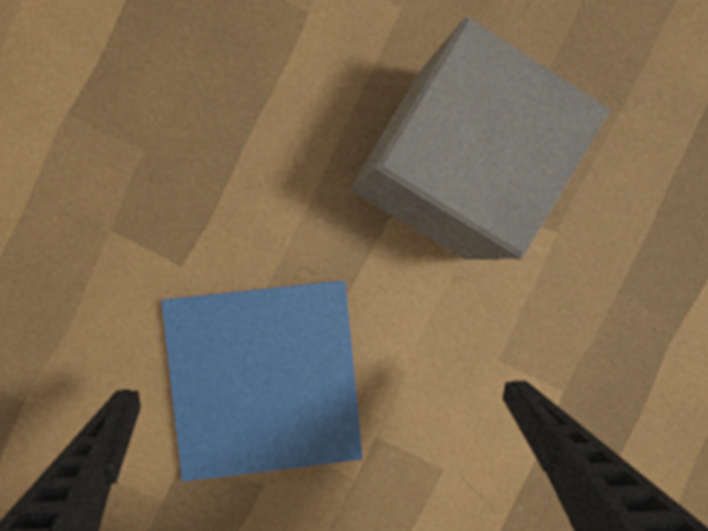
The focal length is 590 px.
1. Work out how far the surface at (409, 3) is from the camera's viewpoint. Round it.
7 inches
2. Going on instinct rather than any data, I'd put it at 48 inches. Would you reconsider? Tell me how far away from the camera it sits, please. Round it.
7 inches
